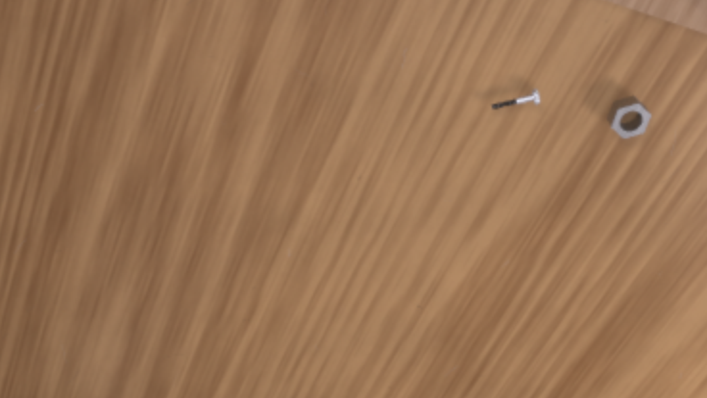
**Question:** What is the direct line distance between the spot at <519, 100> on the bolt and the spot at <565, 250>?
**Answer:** 3.7 inches

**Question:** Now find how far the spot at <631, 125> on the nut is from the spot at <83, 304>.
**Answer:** 11.4 inches

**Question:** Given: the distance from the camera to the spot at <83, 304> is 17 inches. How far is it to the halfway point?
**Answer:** 8.5 inches

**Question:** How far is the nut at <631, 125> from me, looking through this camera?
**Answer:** 14.7 inches

